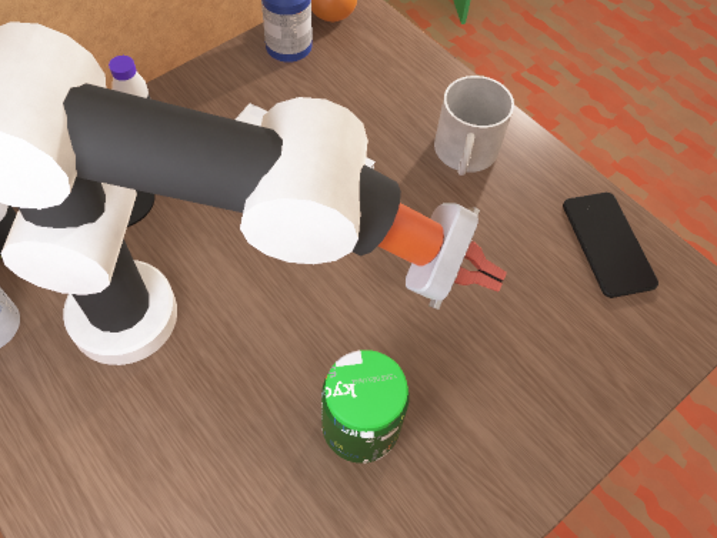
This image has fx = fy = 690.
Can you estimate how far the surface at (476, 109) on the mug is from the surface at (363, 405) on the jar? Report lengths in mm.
about 488 mm
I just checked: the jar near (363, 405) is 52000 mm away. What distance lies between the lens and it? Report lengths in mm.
Roughly 641 mm. The 52000 mm figure must have the wrong number or unit.
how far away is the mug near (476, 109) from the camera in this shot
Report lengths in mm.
about 948 mm
